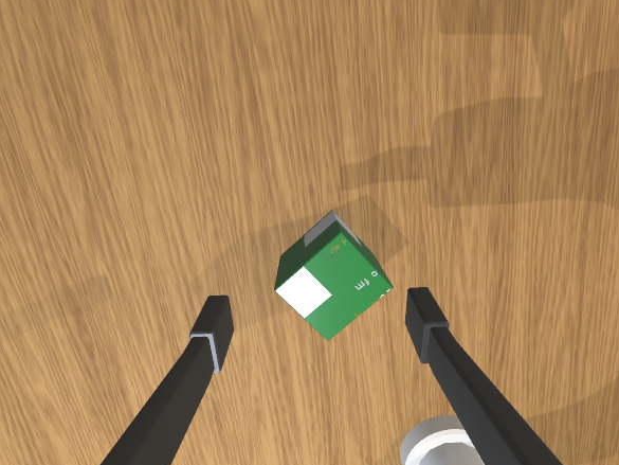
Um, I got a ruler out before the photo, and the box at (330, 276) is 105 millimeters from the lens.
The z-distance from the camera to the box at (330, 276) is 105 millimeters.
